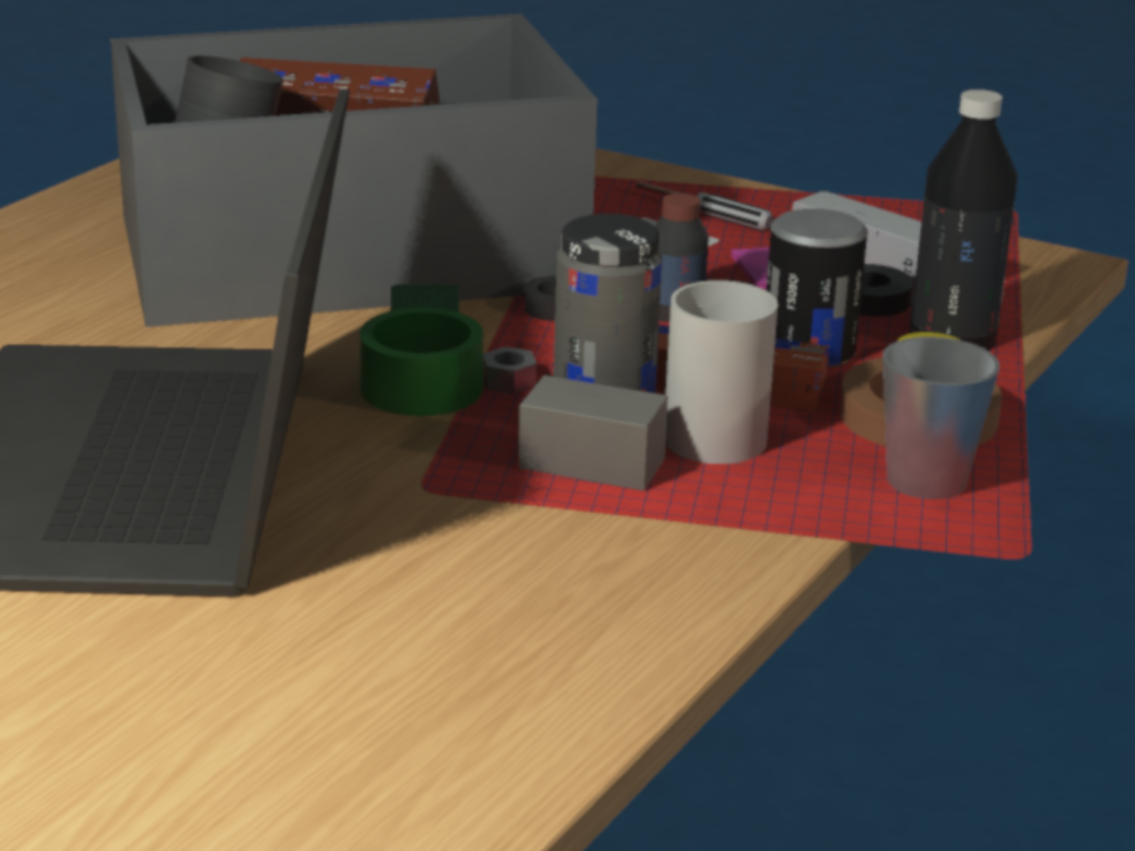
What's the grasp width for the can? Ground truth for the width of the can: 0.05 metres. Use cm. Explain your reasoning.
Actual size = 5.0 cm, as given
So the width is 5.0 cm.
